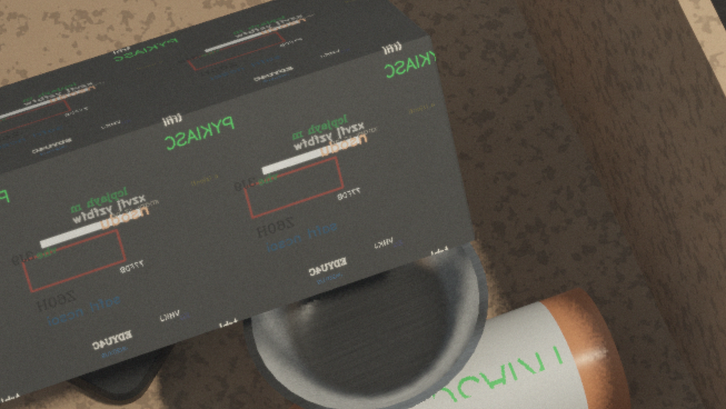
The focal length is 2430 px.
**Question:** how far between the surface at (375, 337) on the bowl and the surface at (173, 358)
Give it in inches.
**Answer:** 3.4 inches

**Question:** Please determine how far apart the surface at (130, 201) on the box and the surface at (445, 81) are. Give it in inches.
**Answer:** 8.2 inches

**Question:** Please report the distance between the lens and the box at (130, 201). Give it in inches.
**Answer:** 28.8 inches

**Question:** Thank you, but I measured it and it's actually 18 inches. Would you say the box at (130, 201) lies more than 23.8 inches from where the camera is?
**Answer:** No

